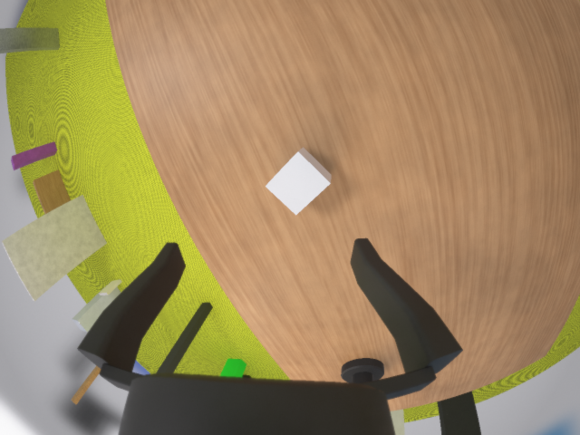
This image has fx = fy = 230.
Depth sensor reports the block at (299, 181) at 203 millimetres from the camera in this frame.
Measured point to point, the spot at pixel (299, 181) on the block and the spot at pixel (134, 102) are 244 millimetres apart.
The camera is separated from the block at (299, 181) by 203 millimetres.
